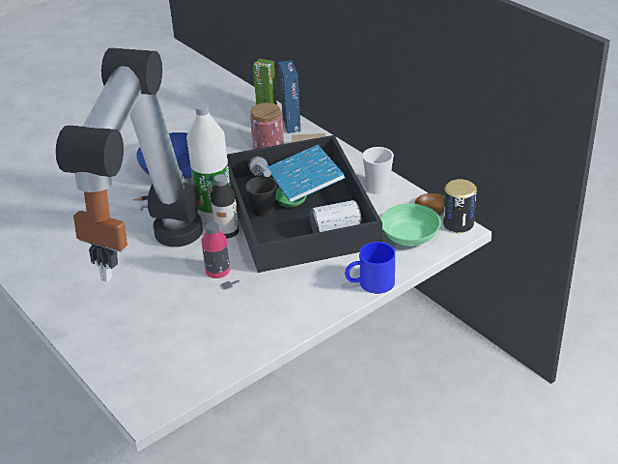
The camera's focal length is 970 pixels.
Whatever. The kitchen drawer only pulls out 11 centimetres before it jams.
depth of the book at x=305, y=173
235 centimetres
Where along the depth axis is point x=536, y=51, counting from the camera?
239 centimetres
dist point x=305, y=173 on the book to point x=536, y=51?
65 centimetres
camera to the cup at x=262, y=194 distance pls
233 centimetres
